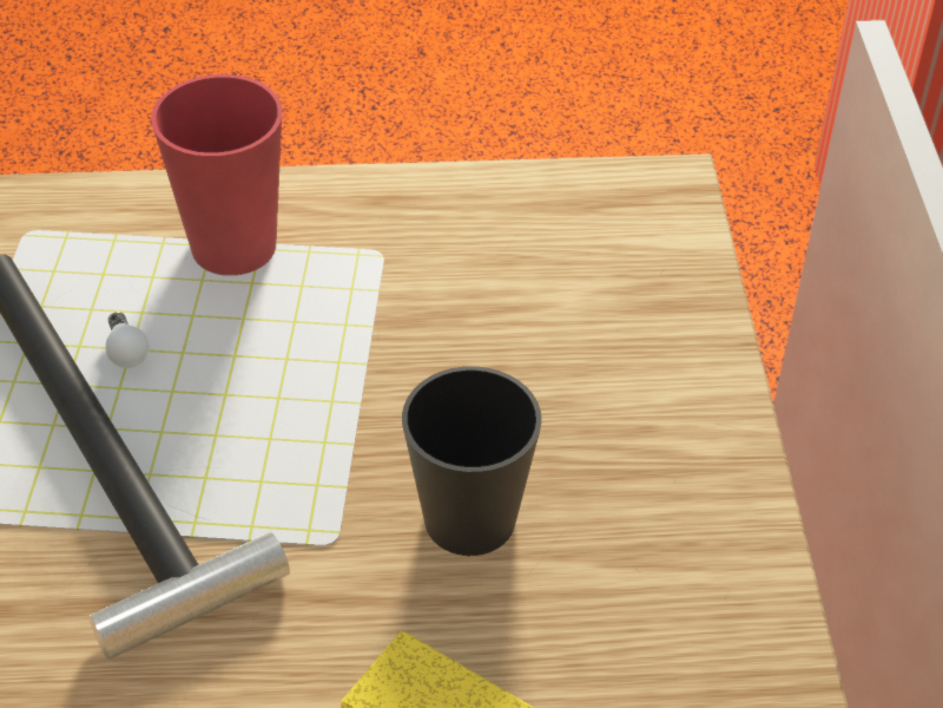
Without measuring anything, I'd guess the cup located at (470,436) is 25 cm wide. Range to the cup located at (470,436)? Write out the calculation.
Physical size ≈ 6.9 cm
Edges: (407, 444), (527, 474)
Size in pixels = √((527 - 407)² + (474 - 444)²) = 124 px
Focal length ≈ 1640 px
Distance = focal length · physical size / size in pixels = 1640 · 6.9 / 124 = 91.3 cm
